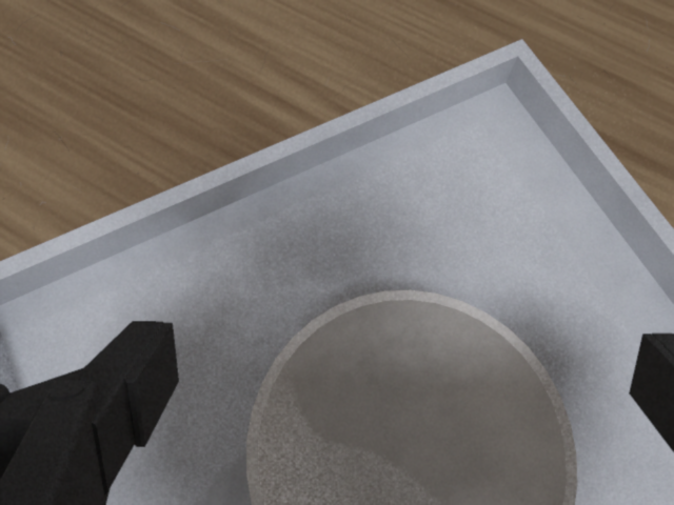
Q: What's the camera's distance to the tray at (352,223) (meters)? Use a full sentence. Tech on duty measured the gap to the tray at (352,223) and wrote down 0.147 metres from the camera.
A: The distance between the lens and the tray at (352,223) is 0.147 metres.
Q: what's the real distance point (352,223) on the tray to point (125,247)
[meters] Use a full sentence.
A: As the crow flies, point (352,223) on the tray to point (125,247) is 0.058 metres.
